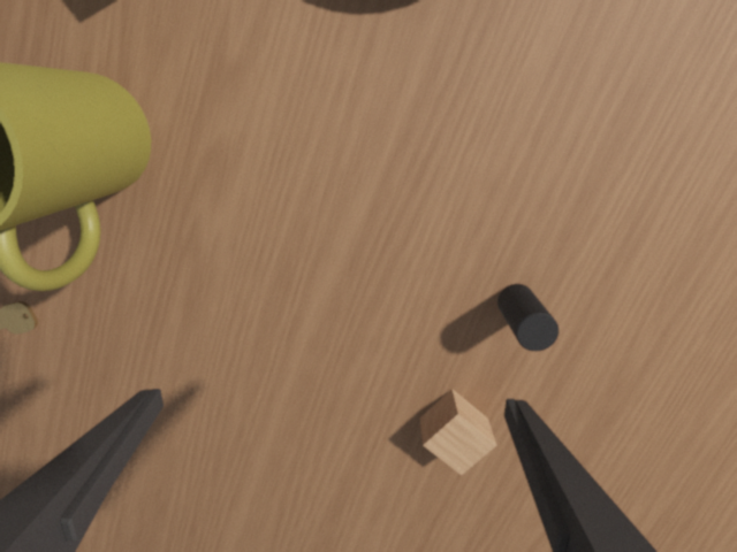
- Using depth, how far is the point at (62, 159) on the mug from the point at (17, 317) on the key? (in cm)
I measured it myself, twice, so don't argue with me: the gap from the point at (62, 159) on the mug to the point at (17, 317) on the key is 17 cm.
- 17 cm
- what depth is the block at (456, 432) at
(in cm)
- 31.6 cm
